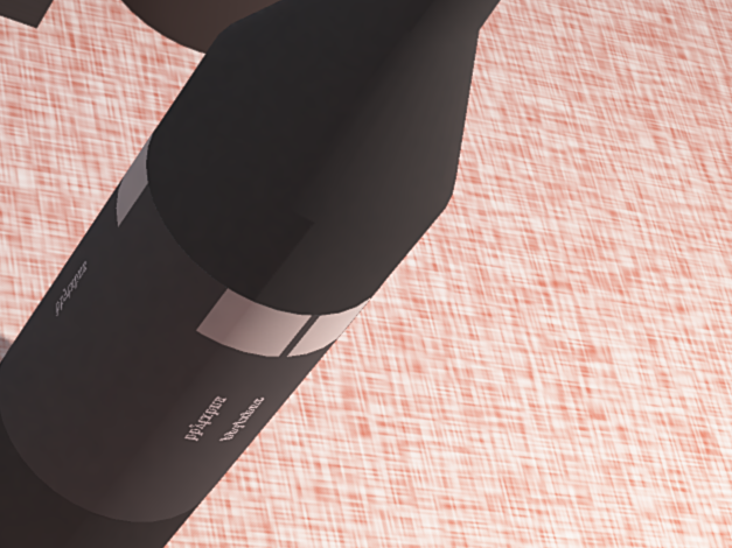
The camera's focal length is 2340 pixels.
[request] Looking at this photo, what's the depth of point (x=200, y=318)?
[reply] 62.9 cm
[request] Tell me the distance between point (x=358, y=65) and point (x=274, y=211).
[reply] 4.5 cm
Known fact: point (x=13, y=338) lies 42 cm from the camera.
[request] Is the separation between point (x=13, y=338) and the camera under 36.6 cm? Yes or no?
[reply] No
